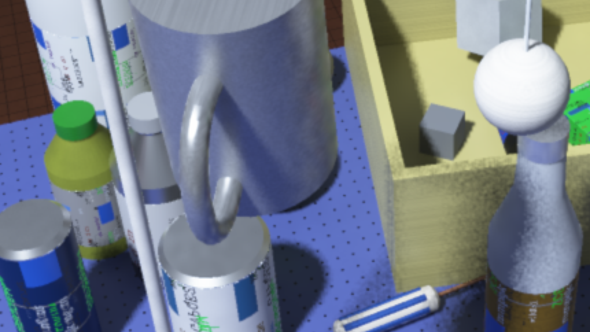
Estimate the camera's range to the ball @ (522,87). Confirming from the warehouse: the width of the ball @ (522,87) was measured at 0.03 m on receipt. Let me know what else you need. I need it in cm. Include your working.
Actual size = 3.0 cm (as stated)
Endpoints: (474, 87), (570, 87)
Size in pixels = 570 - 474 = 96 px
Focal length ≈ 1170 px
Depth = focal length * actual size / size in pixels = 1170 * 3.0 / 96 = 36.6 cm
